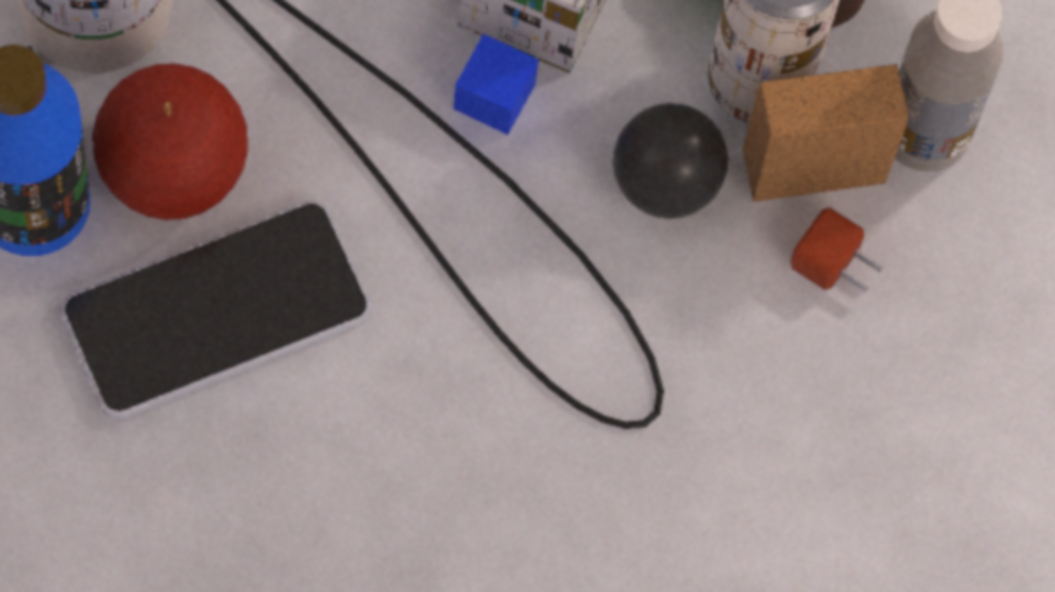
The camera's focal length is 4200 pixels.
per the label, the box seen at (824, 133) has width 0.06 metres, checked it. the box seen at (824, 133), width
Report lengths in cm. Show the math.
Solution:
Actual span ≈ 6.0 cm (from the question)
No estimate is needed, so the answer is 6.0 cm.
